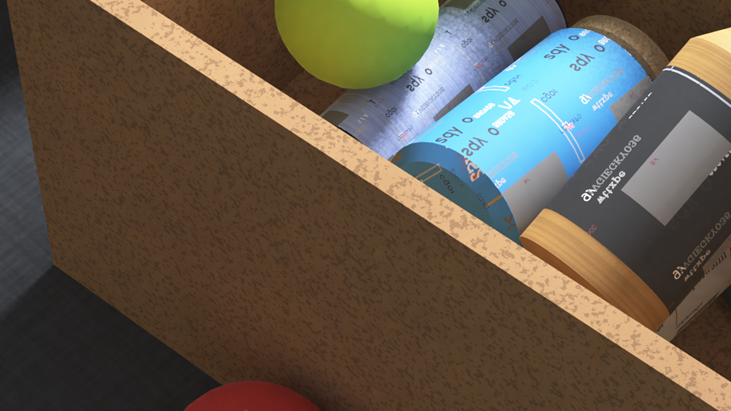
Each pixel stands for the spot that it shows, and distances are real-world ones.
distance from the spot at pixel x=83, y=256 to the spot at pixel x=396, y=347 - 213mm
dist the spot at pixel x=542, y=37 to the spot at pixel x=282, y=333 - 195mm
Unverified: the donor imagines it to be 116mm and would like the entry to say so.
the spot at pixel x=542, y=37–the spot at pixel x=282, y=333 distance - 195mm
